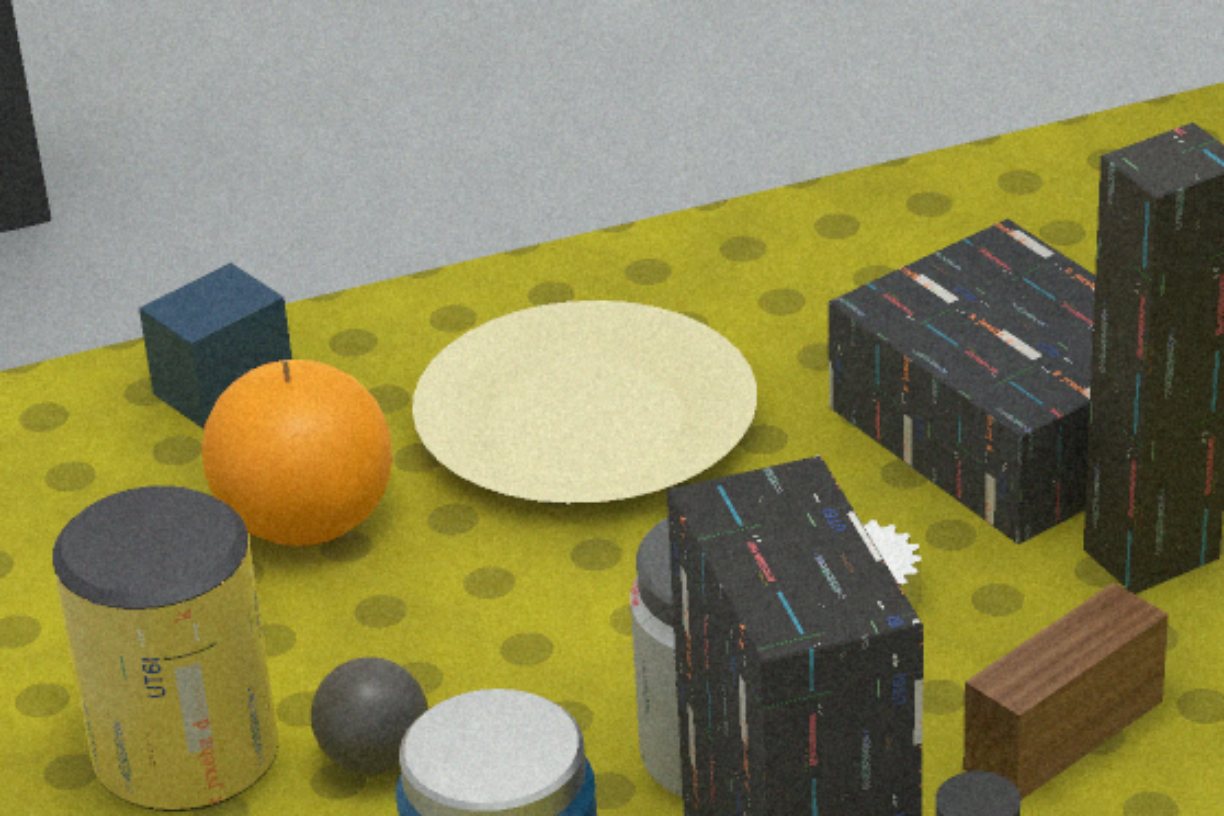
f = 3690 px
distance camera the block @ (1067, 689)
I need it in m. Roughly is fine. approx. 1.4 m
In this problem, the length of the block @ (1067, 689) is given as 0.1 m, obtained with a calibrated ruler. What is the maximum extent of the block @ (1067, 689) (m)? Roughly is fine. 0.1 m
